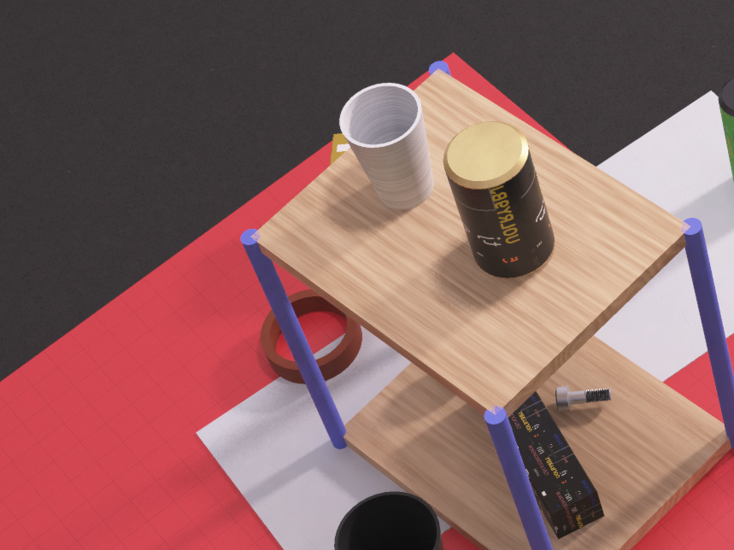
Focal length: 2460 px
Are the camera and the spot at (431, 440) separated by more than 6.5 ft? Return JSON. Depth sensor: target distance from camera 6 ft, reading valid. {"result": false}
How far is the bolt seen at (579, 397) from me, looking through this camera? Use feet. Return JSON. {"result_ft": 5.9}
